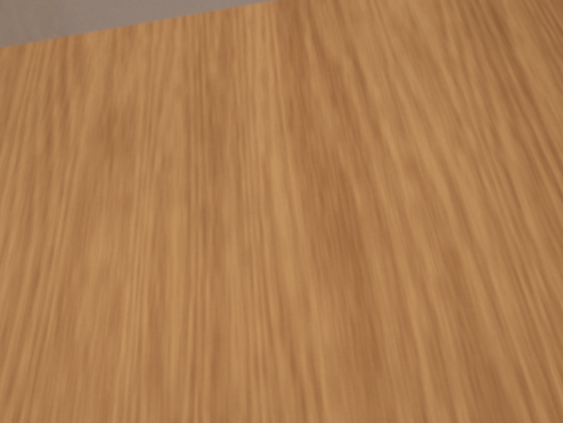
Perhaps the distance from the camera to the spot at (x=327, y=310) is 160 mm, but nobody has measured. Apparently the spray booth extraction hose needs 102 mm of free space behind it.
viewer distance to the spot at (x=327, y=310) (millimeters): 194
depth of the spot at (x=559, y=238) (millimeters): 203
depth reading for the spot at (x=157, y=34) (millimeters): 296
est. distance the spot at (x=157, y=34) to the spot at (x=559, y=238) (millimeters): 207
